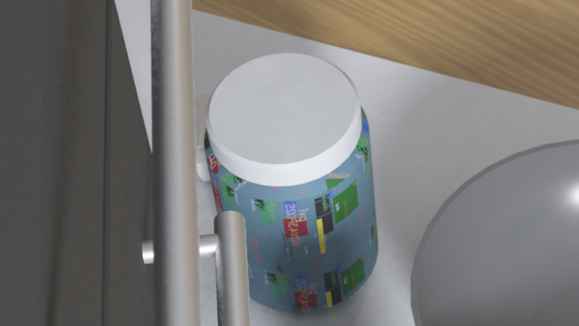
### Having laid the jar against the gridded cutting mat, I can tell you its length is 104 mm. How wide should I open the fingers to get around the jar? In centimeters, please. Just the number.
6

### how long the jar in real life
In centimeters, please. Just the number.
10.4

